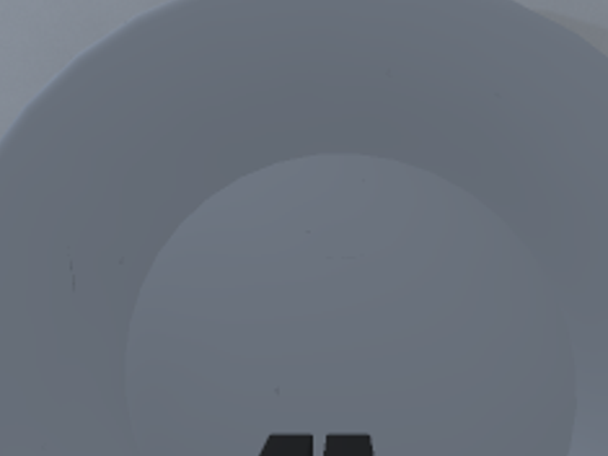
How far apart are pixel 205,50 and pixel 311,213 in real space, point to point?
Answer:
About 0.044 metres apart.
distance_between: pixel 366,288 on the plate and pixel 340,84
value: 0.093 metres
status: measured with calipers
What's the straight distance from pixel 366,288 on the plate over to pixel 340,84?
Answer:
It comes to 0.093 metres.
